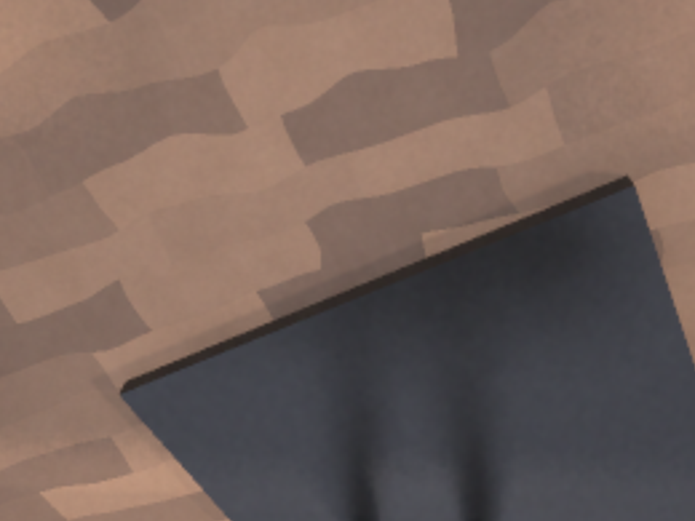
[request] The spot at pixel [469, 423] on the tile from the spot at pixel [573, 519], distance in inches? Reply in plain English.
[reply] About 1.4 inches, straight-line.
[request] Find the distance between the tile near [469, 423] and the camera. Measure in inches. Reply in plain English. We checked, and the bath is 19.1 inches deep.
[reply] I'd say 5.1 inches.
